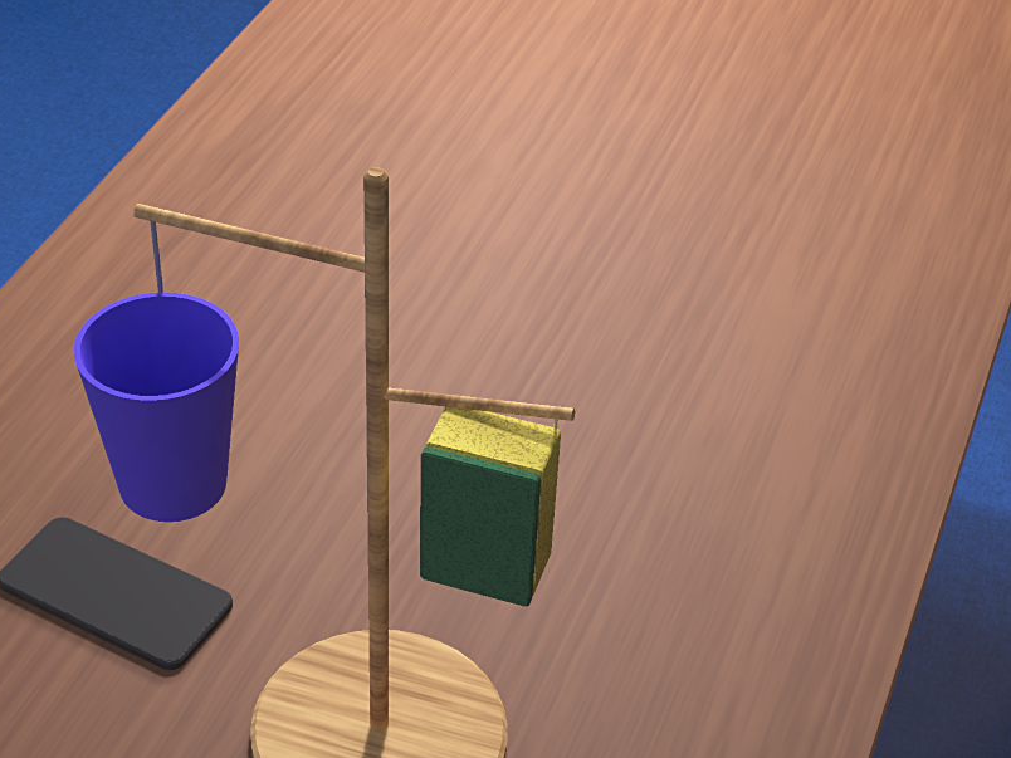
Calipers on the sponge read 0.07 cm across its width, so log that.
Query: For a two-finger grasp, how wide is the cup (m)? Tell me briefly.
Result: The cup: about 0.07 metres.
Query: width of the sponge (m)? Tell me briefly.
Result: That 0.07 cm doesn't fit this picture. I'd estimate 0.07 metres.
